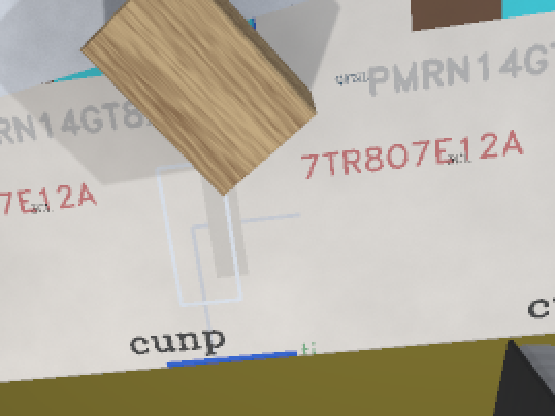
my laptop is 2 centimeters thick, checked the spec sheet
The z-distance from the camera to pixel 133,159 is 40 centimeters.
